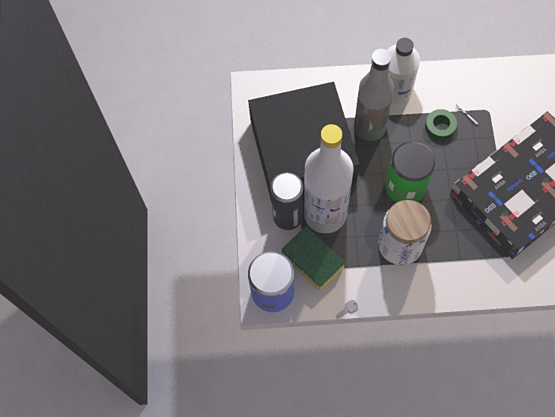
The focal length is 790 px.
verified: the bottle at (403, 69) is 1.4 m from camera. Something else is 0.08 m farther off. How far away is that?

1.48 m

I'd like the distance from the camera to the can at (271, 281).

1.26 m

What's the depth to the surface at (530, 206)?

1.36 m

